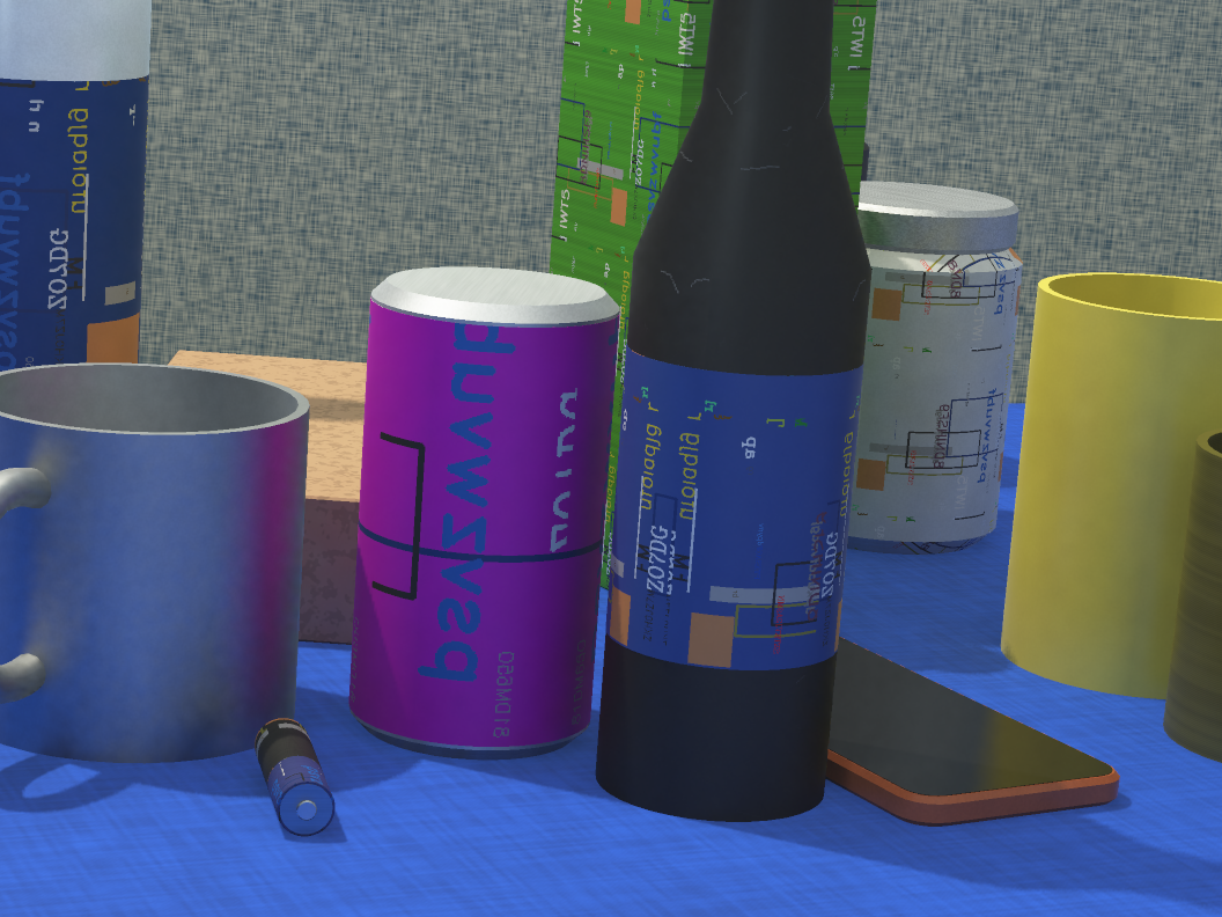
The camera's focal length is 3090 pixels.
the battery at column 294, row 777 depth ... 75 cm
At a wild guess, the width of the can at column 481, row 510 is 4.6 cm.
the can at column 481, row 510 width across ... 6.5 cm
